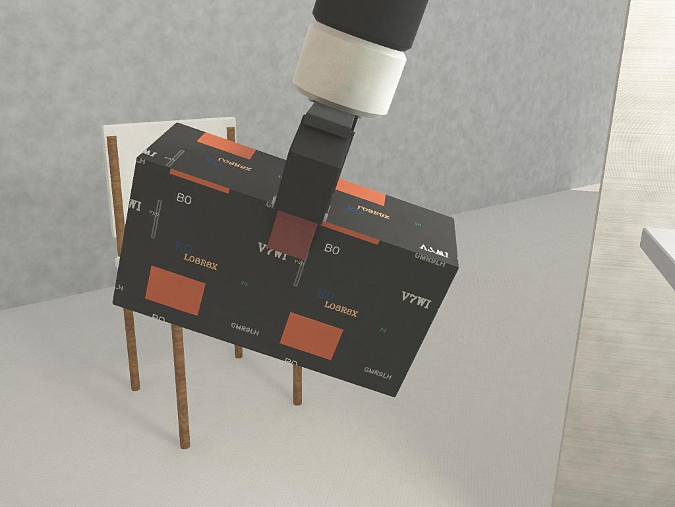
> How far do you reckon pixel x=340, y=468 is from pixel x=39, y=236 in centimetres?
169.9 centimetres.
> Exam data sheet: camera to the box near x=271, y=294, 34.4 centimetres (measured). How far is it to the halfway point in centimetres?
17.2 centimetres.
